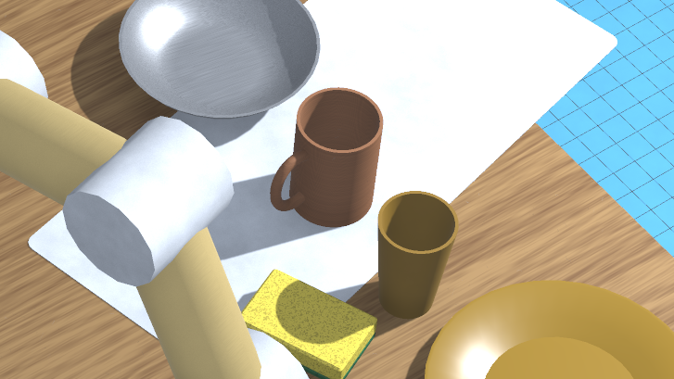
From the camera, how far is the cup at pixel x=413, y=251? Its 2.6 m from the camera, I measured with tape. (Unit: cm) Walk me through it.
Depth ~ 260.0 cm (given)
No estimate is needed, so the answer is 260.0 cm.
